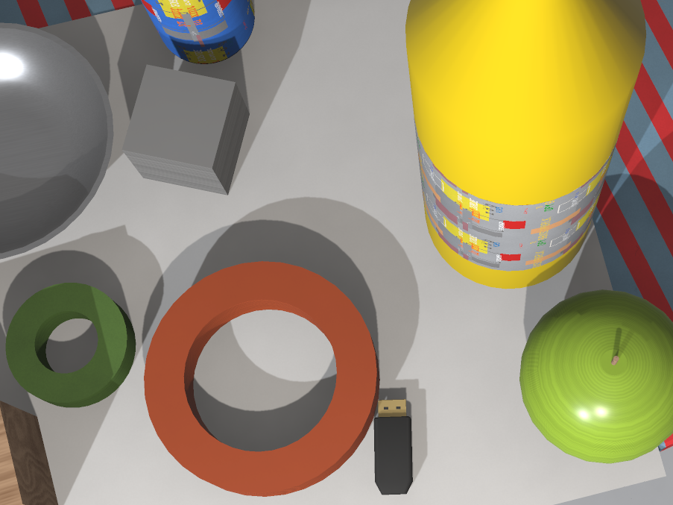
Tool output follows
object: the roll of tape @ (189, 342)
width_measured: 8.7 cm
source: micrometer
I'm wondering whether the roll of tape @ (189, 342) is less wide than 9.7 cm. yes
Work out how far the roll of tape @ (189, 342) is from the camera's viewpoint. 51.8 cm
